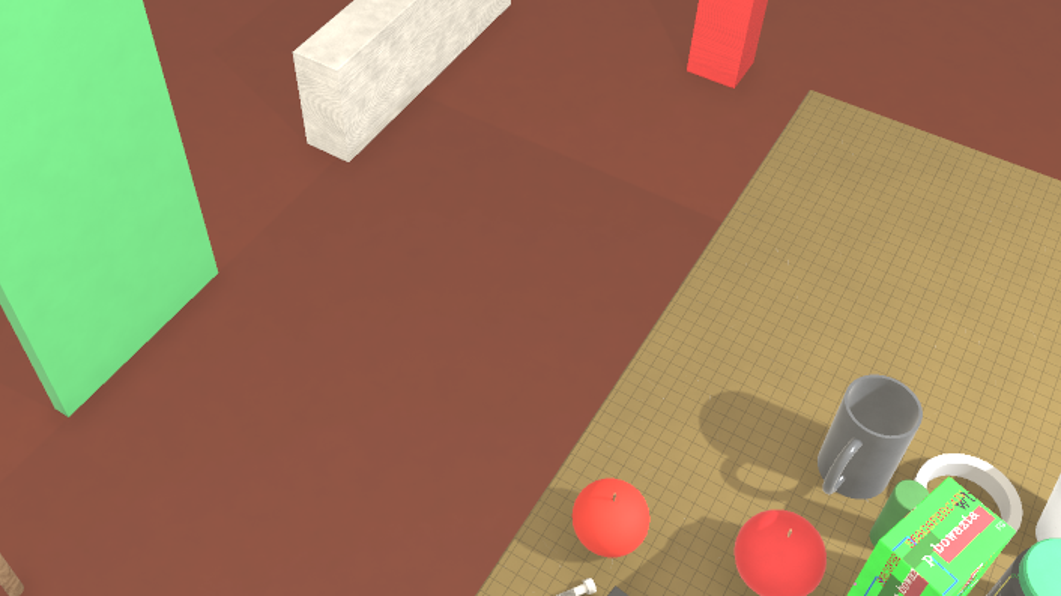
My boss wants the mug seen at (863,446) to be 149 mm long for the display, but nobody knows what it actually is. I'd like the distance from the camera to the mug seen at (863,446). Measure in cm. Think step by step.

Physical span ≈ 12.1 cm
Opposite edges: (845, 495), (894, 380)
Span in pixels = √((894 - 845)² + (495 - 380)²) = 125 px
Focal length ≈ 1090 px
Distance from the camera = focal length × physical span / span in pixels = 1090 × 12.1 / 125 = 105.5 cm
